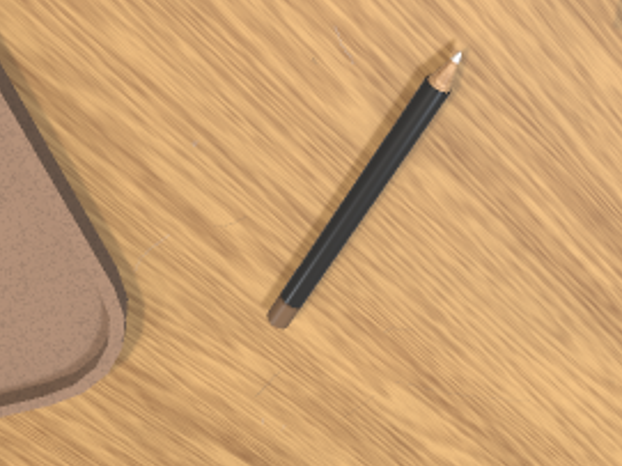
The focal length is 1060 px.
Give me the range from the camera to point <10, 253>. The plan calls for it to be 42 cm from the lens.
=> roughly 36.3 cm
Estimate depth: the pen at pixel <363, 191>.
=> roughly 34.2 cm
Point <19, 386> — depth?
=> roughly 40.5 cm
